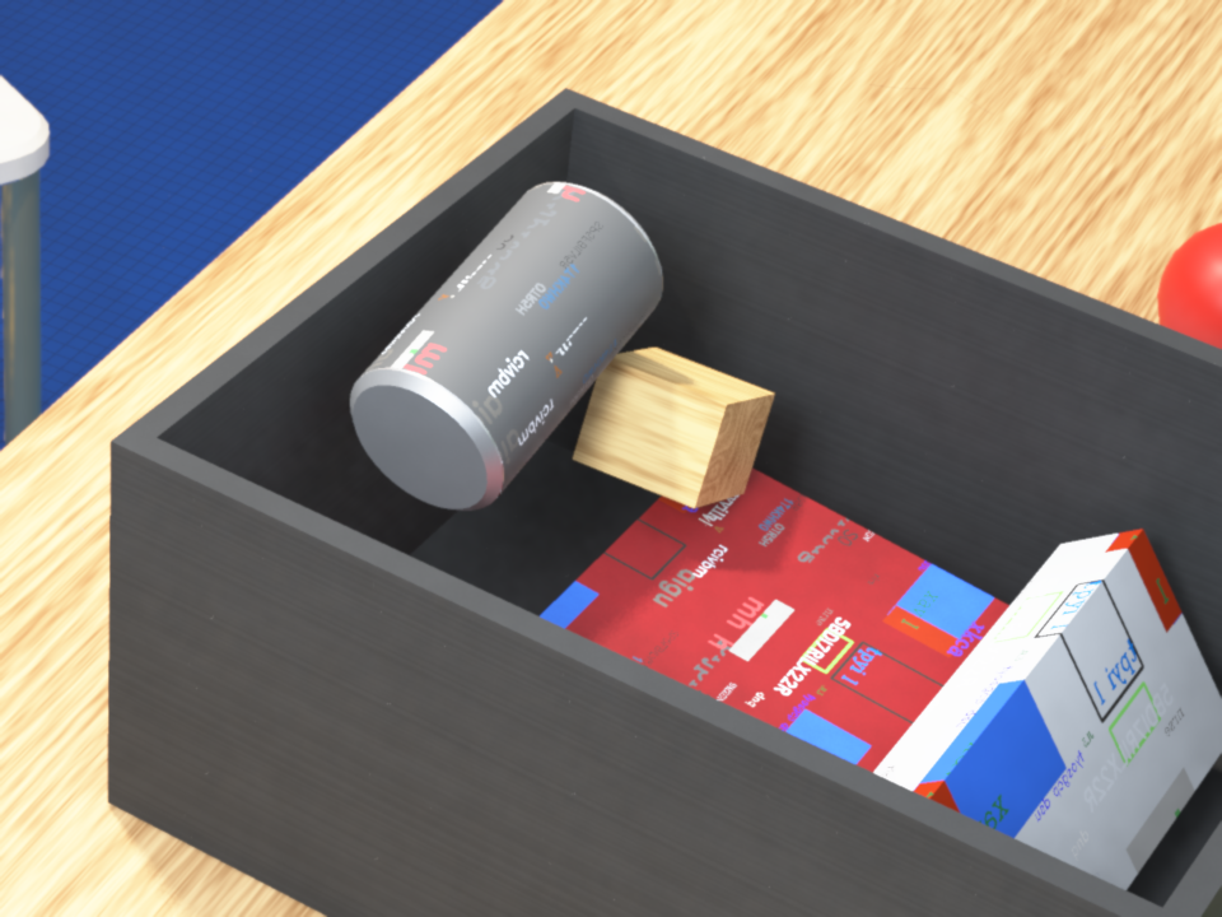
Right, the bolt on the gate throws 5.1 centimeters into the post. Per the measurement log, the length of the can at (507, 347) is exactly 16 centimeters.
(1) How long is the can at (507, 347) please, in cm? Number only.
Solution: 16
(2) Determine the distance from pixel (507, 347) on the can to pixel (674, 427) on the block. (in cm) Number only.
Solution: 11.2
